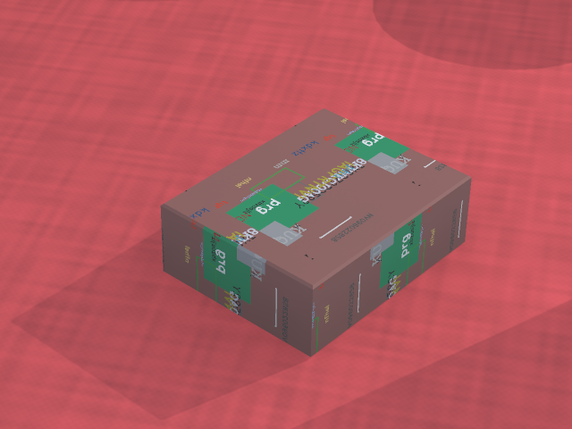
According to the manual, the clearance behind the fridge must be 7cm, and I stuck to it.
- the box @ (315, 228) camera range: 47cm
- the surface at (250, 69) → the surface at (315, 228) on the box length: 15cm
